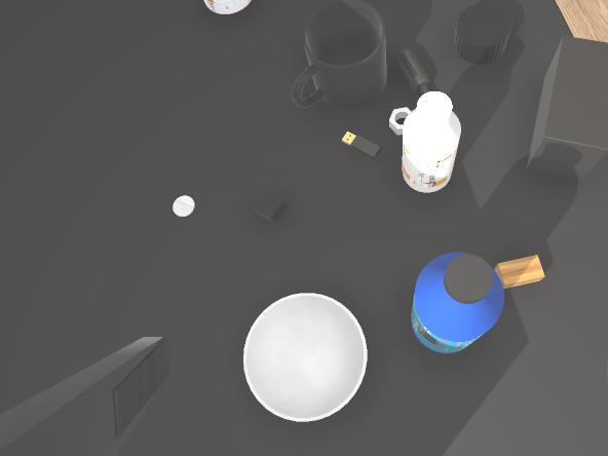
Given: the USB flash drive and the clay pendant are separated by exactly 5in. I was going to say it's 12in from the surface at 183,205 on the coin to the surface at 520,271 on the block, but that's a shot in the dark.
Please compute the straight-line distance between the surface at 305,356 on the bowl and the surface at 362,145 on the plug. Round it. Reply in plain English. Around 9in, point to point.
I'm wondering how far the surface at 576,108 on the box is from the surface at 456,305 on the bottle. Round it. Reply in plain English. roughly 10in
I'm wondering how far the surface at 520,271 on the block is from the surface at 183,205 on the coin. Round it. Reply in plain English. Roughly 14in in a straight line.
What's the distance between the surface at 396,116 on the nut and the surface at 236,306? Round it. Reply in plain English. Estimated: 11in.
